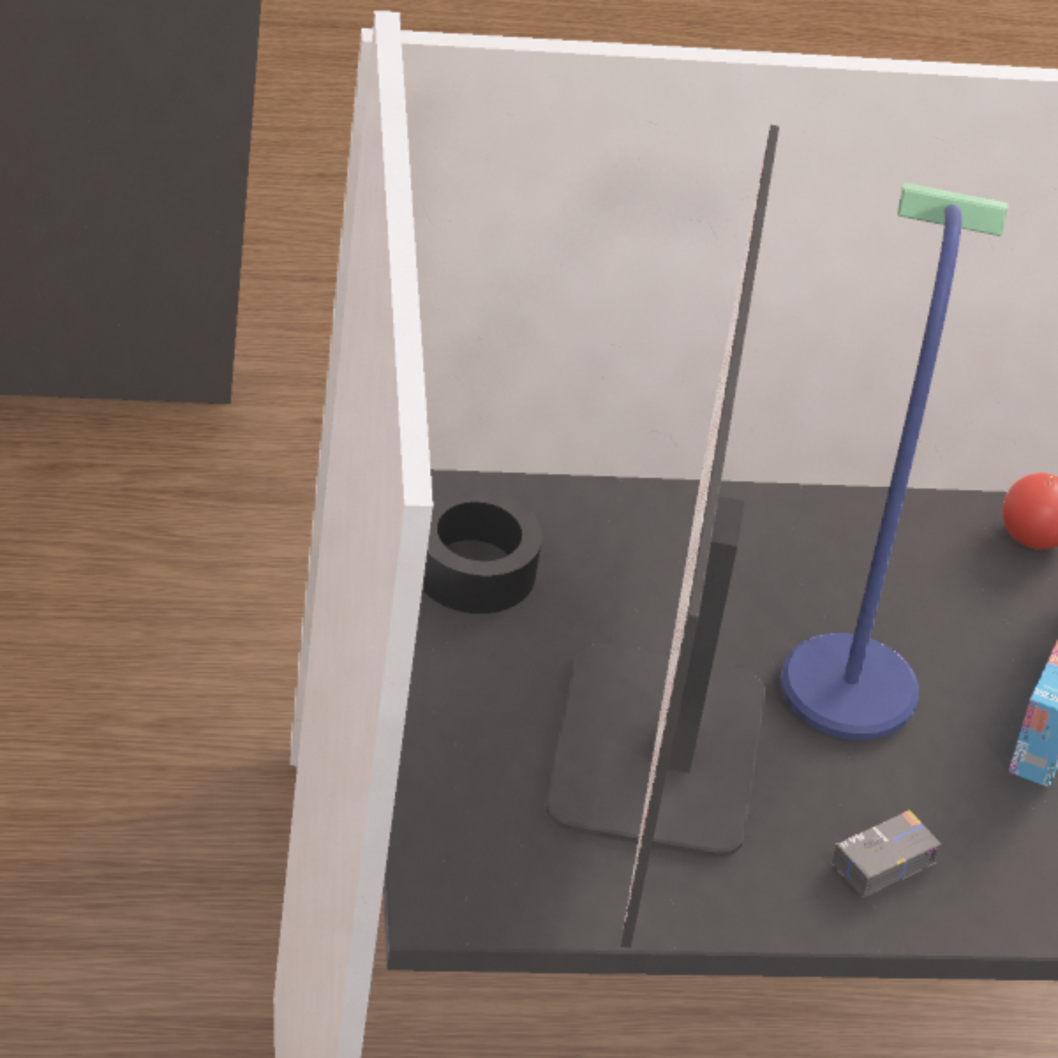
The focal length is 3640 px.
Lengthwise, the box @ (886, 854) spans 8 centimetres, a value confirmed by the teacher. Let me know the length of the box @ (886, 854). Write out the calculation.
Physical size = 8.0 cm (given)
Answer: 8.0 cm
